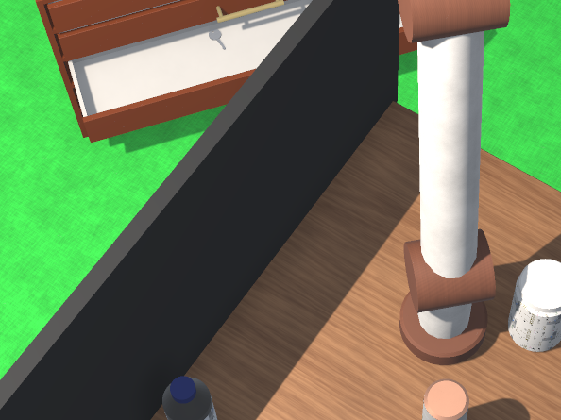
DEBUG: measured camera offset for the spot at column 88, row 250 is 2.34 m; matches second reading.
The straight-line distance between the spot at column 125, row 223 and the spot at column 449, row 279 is 1.14 m.
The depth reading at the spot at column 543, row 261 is 1.36 m.
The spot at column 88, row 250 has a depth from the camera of 2.34 m.
